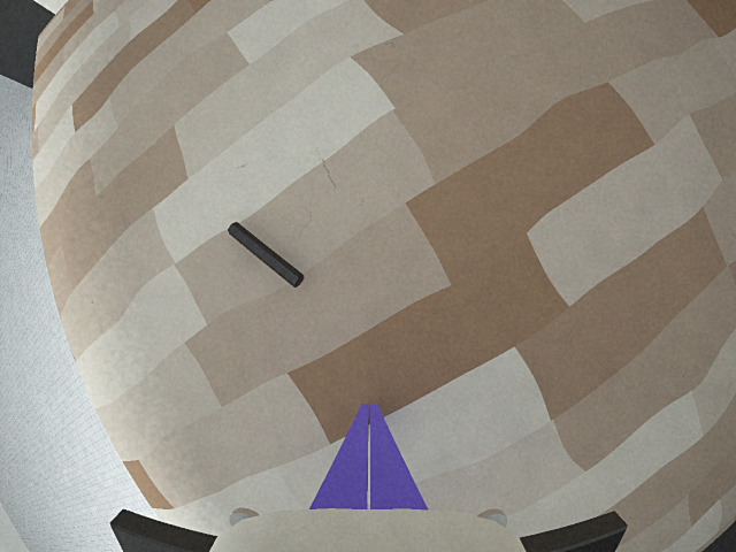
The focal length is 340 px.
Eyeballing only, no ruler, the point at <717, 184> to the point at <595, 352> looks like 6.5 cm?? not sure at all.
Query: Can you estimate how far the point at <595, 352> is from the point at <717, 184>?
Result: 10.7 cm.
